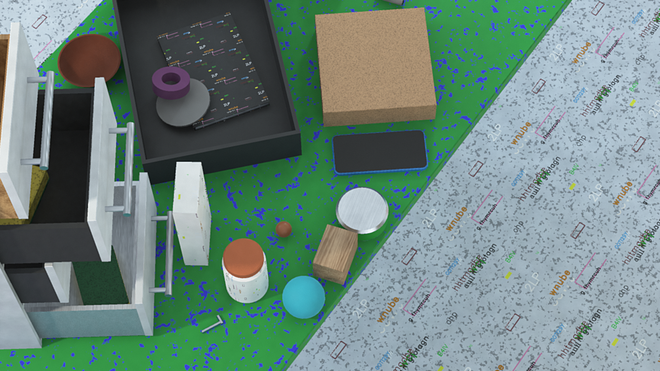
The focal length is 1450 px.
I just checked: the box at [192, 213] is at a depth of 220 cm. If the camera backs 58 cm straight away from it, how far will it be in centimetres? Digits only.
278

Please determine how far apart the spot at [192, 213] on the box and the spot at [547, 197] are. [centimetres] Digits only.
142

